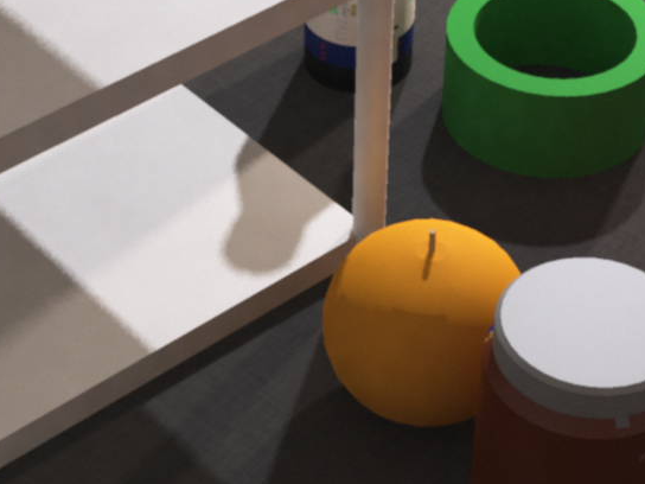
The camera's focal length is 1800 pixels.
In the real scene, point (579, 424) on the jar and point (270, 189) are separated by 25 centimeters, point to point.
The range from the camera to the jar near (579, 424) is 60.4 centimeters.
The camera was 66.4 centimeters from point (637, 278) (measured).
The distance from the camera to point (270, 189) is 85.4 centimeters.
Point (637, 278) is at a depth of 66.4 centimeters.
